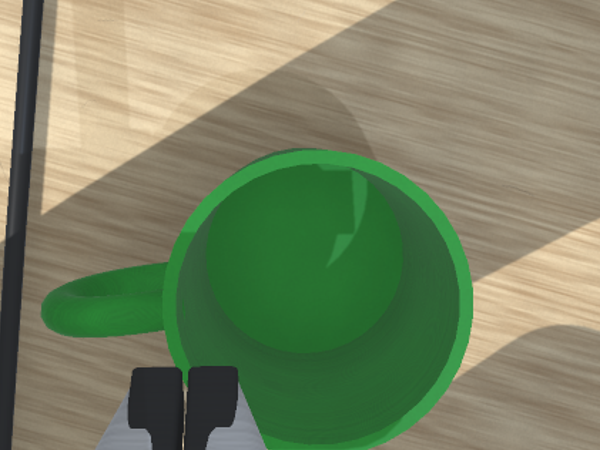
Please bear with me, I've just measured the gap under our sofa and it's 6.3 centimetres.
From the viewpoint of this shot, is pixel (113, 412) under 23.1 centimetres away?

no

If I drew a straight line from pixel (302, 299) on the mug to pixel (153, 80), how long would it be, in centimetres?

~8.4 centimetres

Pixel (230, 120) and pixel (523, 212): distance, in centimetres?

~9.8 centimetres

